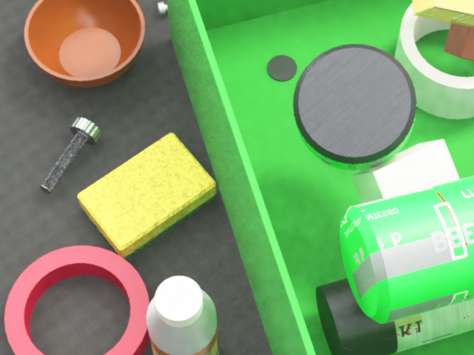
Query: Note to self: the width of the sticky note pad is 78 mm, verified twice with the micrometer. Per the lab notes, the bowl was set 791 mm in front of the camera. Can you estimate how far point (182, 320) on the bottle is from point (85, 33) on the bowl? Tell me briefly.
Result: Straight line: 265 mm.
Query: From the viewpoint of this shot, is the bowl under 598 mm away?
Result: No.
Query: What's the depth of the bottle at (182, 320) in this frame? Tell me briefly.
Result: 601 mm from the camera.
